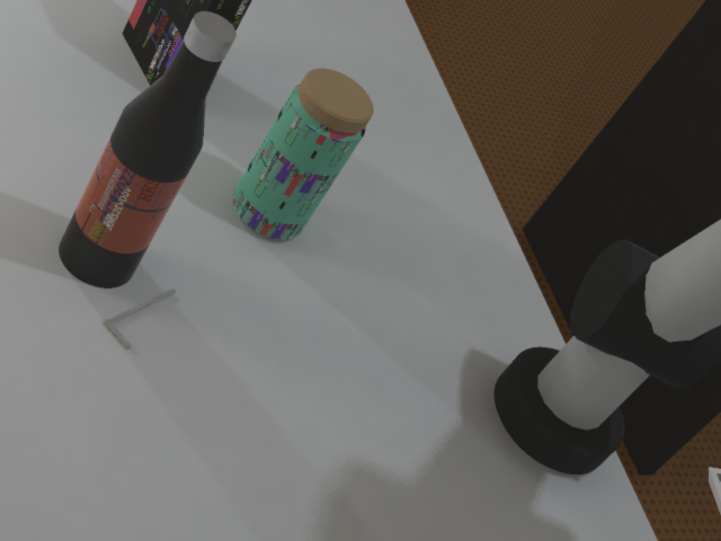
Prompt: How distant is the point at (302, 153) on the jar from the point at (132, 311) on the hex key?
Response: I'd say 18.7 cm.

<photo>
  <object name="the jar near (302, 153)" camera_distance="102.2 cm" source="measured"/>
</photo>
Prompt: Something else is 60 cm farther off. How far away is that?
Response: That would be 162.2 cm.

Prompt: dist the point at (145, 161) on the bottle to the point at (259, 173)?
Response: Straight line: 18.8 cm.

